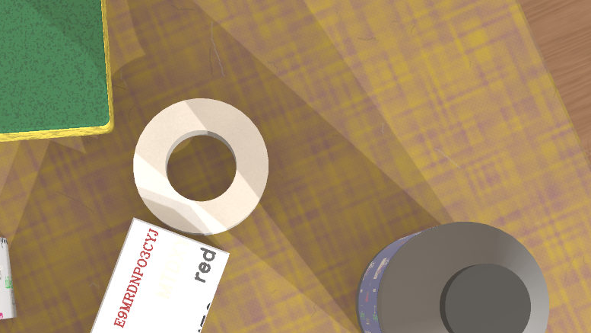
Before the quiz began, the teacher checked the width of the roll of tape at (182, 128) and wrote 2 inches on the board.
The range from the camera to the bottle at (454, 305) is 16 inches.
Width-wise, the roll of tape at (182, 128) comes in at 2 inches.
